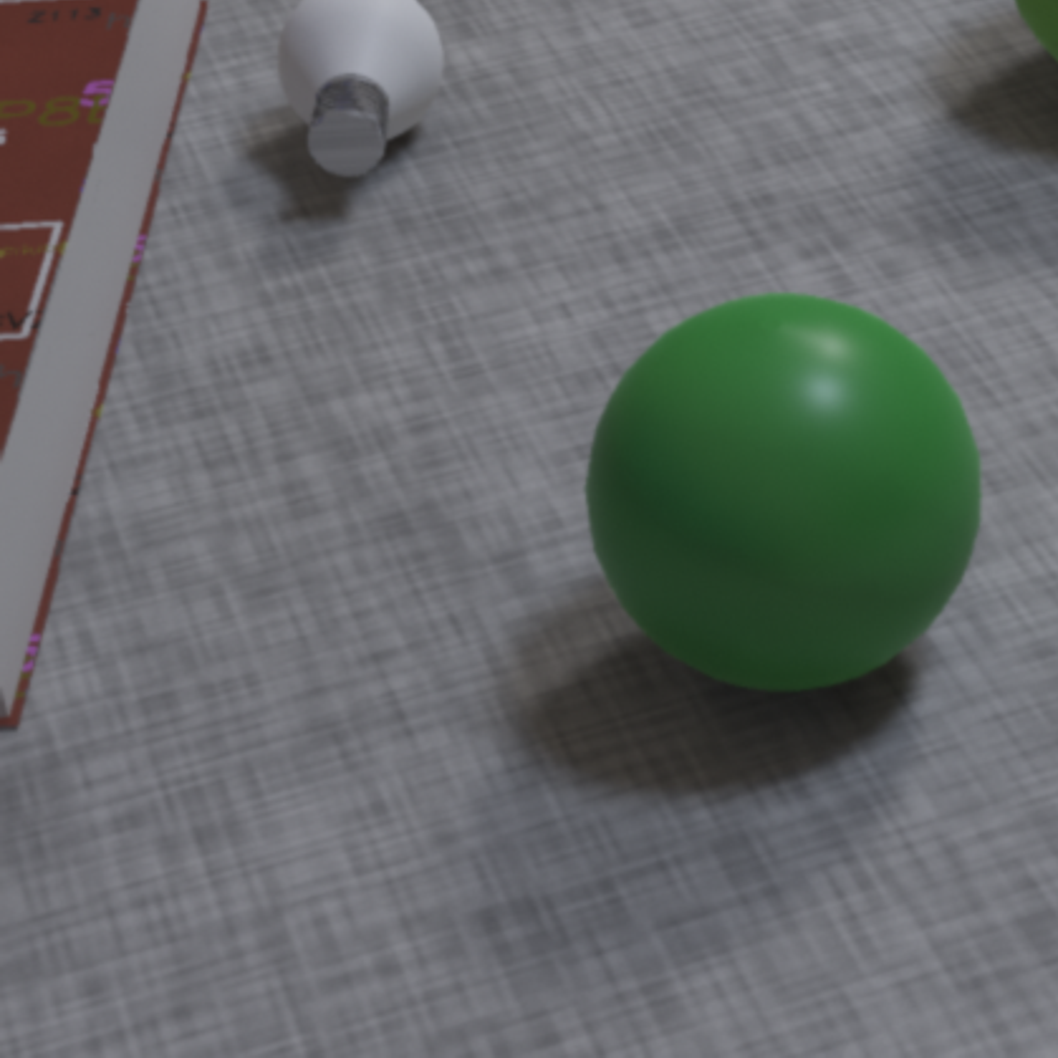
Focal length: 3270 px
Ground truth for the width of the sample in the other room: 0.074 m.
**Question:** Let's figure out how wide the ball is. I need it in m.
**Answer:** 0.055 m

